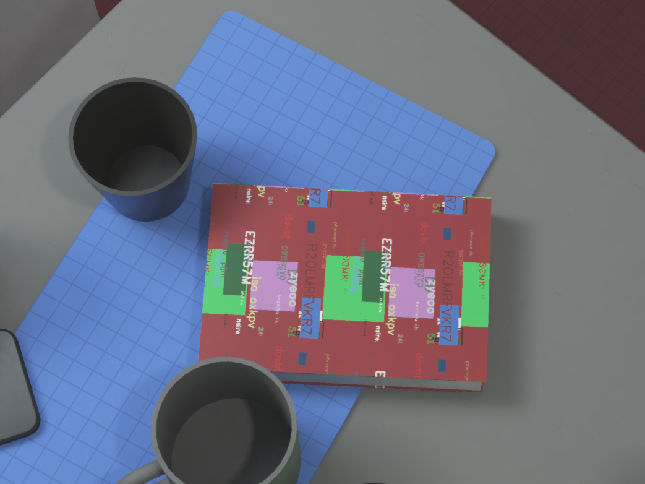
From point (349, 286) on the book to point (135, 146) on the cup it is 18 cm.
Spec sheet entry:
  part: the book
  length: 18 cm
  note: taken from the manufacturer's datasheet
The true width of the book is 13 cm.
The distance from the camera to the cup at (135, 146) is 111 cm.
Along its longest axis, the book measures 18 cm.
